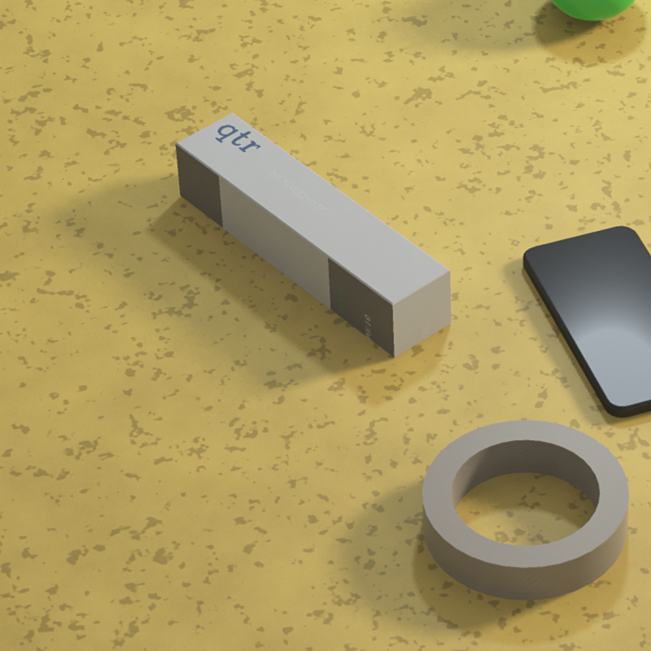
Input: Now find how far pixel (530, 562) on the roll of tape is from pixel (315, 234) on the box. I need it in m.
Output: approximately 0.26 m
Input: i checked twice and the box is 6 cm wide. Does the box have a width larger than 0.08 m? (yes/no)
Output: no
